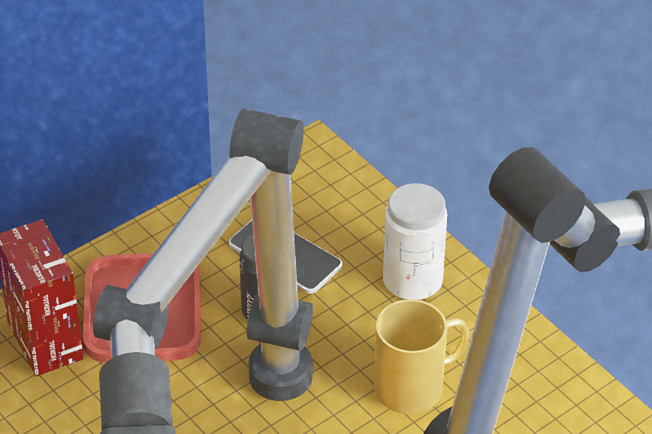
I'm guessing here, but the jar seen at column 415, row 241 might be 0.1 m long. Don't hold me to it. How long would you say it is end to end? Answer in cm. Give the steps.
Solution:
Distance ≈ 262.5 cm
Edge pixels: (412, 299), (417, 183)
Size in pixels = sqrt((417 - 412)^2 + (299 - 183)^2) = 116 px
Focal length ≈ 2090 px
Physical size = distance * size in pixels / focal length = 262.5 * 116 / 2090 = 14.6 cm
